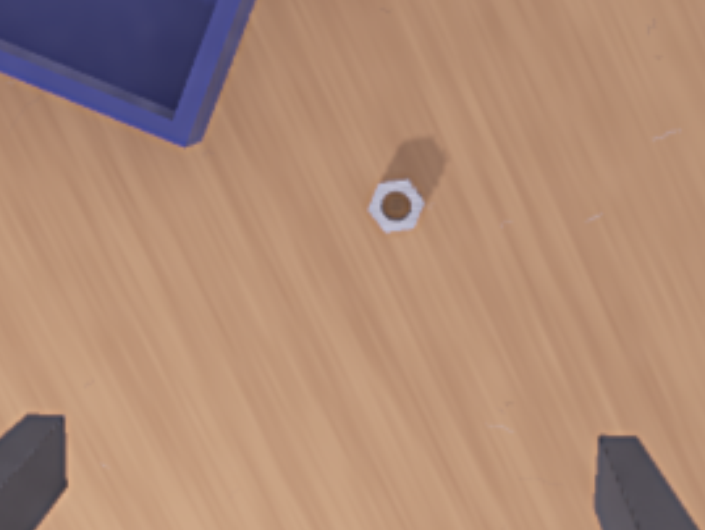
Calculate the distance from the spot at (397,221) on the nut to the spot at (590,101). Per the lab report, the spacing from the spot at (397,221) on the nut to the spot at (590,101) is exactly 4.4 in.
4.4 in
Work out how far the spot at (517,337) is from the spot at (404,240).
3 in
